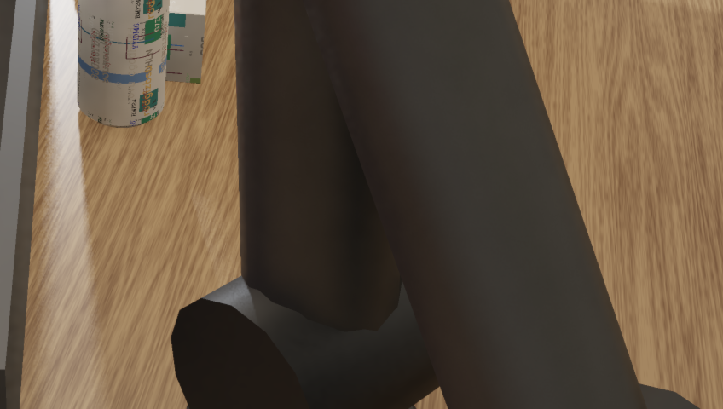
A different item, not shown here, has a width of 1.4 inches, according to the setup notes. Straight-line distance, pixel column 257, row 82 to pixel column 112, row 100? 16.4 inches.
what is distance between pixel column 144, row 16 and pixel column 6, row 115 7 inches.
